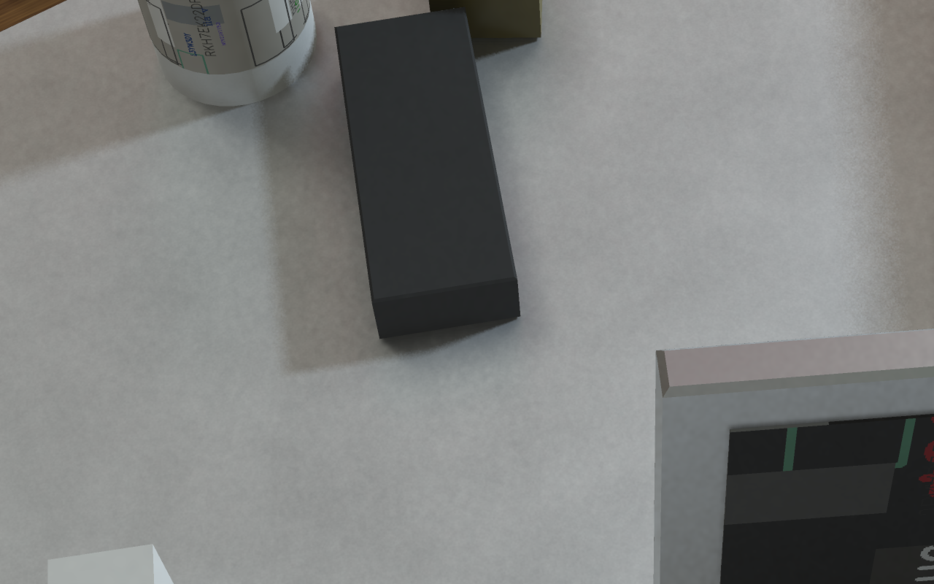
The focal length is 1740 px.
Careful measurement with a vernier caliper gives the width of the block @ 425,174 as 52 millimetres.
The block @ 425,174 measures 52 millimetres across.
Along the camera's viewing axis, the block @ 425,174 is 642 millimetres out.
